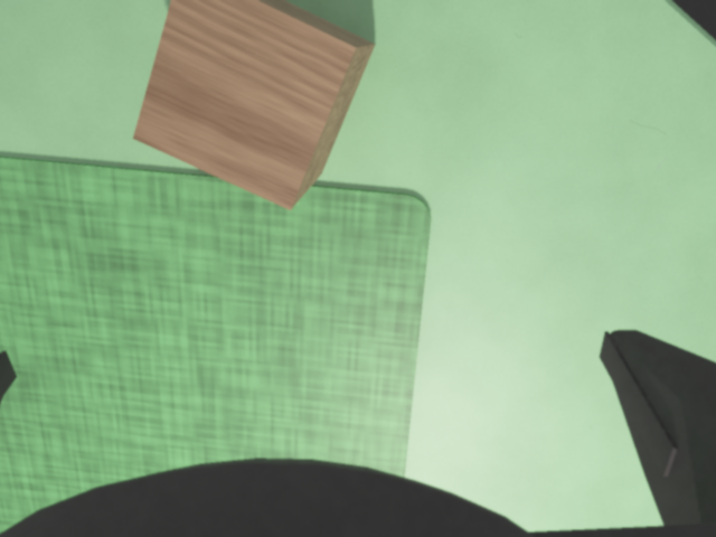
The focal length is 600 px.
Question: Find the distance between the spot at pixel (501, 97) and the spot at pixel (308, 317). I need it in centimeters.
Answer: roughly 12.8 cm

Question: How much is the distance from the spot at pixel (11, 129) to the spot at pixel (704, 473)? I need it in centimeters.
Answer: roughly 28.5 cm

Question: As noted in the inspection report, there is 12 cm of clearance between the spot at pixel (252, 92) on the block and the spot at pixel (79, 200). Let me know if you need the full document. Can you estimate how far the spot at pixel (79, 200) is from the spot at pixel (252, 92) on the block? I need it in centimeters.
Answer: 12 cm

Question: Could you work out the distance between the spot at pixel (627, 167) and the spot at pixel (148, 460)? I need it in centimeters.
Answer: roughly 26.6 cm

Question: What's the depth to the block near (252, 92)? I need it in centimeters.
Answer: roughly 18.6 cm

